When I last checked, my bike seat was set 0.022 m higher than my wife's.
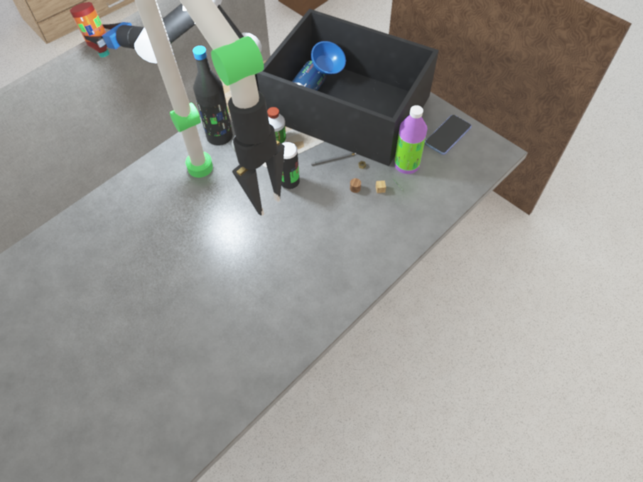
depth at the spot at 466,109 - 2.15 m.
